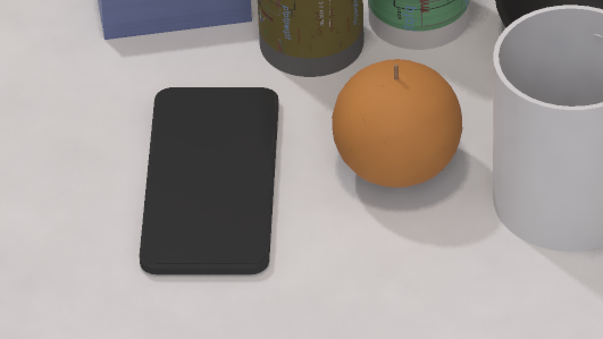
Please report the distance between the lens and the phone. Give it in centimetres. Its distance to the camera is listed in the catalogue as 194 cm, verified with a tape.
The answer is 194 cm.
